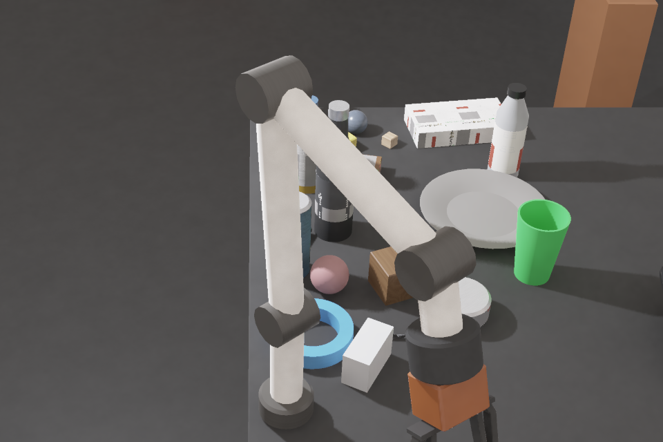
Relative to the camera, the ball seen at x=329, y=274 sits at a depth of 1.45 meters.
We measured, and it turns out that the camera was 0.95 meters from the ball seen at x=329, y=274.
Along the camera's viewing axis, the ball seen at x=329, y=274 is 0.95 meters out.
